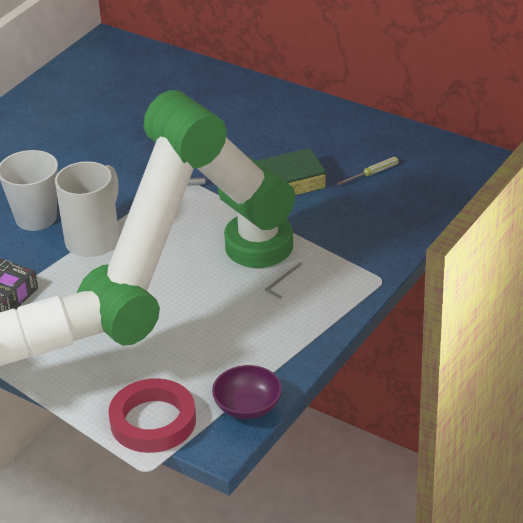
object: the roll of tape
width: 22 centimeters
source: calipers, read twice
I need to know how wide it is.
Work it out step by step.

Physical size ≈ 22.0 cm (given)
No estimate is needed, so the answer is 22.0 cm.
